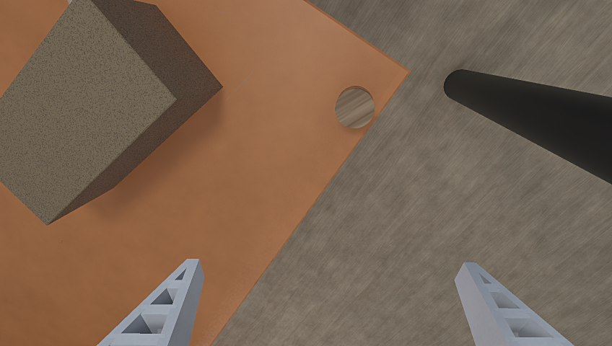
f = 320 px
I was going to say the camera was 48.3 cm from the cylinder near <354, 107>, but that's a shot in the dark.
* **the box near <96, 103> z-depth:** 24 cm
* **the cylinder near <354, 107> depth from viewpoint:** 27.4 cm
